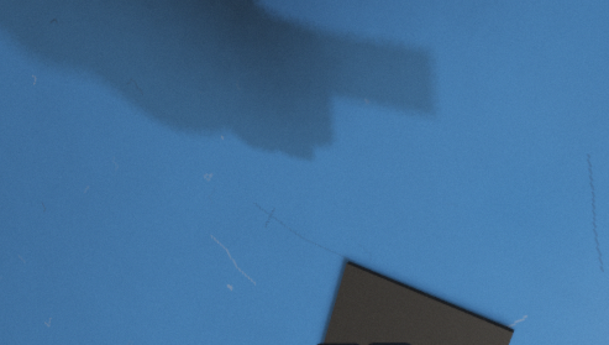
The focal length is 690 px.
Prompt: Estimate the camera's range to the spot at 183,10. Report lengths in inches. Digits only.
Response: 9.6

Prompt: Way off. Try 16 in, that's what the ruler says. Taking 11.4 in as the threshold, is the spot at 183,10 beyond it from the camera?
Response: yes

